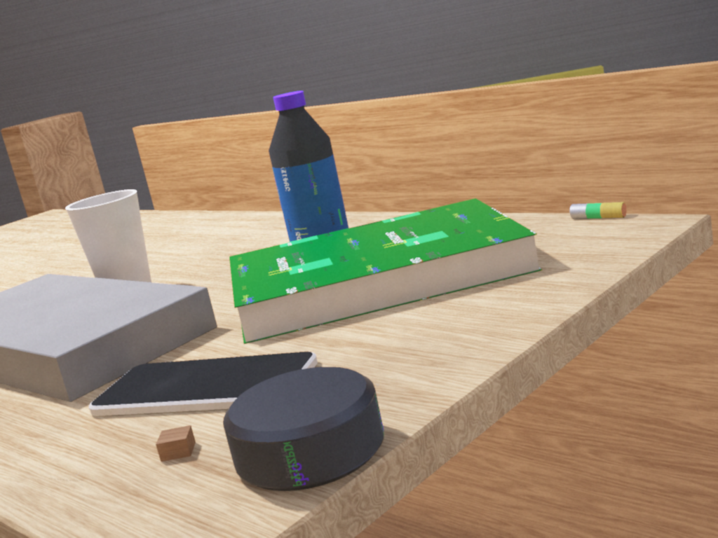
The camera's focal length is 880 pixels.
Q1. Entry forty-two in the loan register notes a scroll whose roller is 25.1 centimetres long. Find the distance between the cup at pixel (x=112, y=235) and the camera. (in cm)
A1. 84.4 centimetres.

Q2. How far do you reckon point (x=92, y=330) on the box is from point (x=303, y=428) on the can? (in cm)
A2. 29.2 centimetres.

